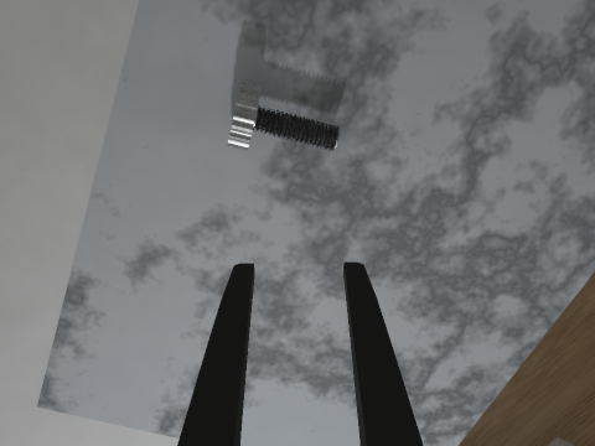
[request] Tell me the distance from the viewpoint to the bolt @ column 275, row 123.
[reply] 27.5 centimetres.
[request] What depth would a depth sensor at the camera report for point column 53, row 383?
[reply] 38.5 centimetres.
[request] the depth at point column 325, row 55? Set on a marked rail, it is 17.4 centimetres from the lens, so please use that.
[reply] 17.4 centimetres.
